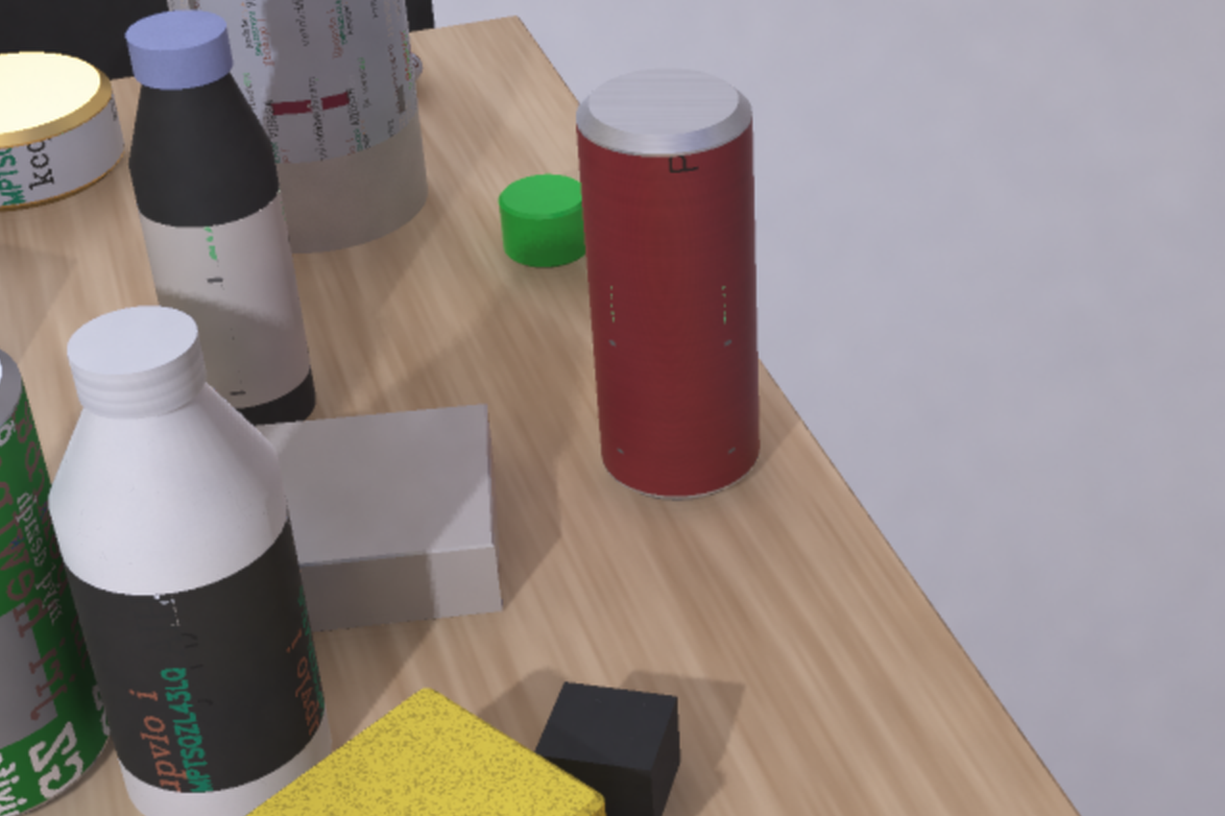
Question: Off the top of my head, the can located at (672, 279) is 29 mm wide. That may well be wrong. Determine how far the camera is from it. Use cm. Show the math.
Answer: True span ≈ 5.1 cm
Edges: (588, 287), (755, 280)
Apparent span = √((755 − 588)² + (287 − 280)²) = 167 px
Focal length ≈ 1980 px
Depth = focal length × true span ÷ apparent span = 1980 × 5.1 ÷ 167 = 60.5 cm
